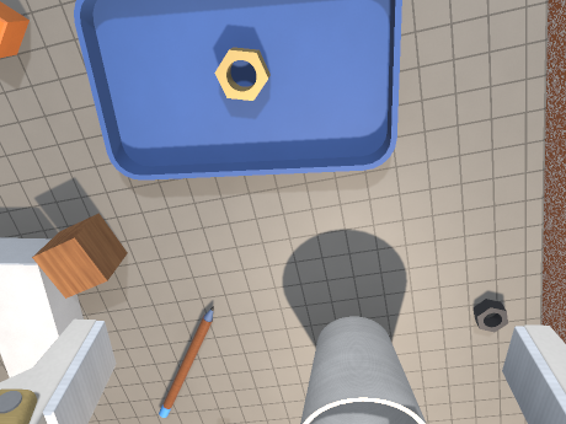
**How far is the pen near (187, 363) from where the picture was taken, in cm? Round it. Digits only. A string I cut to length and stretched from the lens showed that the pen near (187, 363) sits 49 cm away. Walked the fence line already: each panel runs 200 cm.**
49

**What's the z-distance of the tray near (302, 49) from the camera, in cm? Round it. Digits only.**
35

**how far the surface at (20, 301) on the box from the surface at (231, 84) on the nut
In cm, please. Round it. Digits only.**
28

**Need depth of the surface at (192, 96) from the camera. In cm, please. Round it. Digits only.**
37

